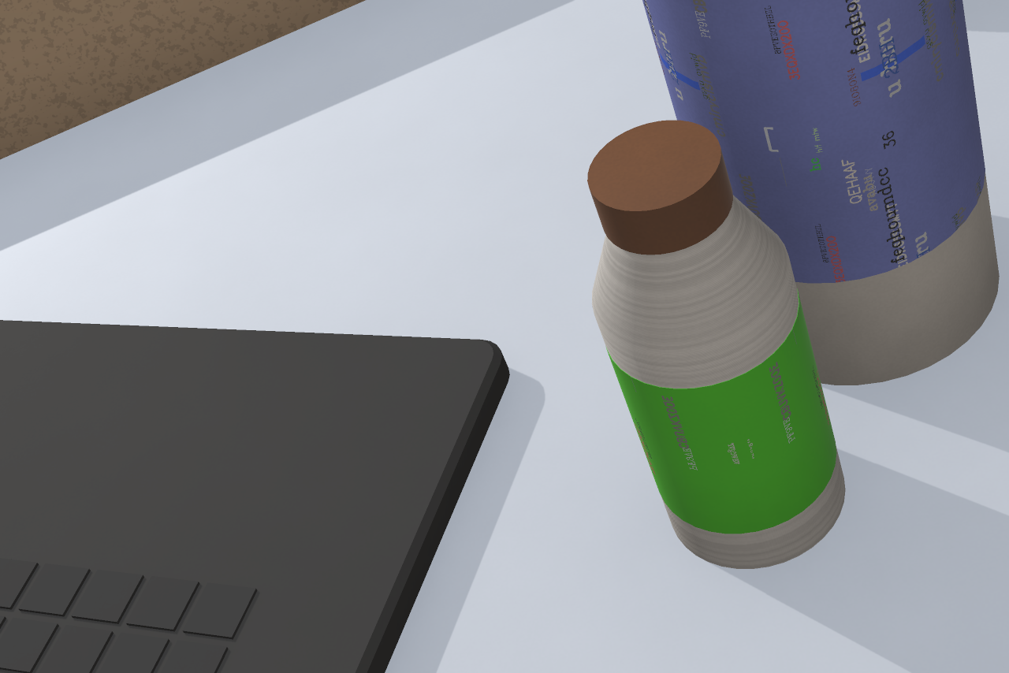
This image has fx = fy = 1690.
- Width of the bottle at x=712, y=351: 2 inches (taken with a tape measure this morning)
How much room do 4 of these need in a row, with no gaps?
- That comes to 8 inches.
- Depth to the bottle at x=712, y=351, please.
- Depth: 17 inches.
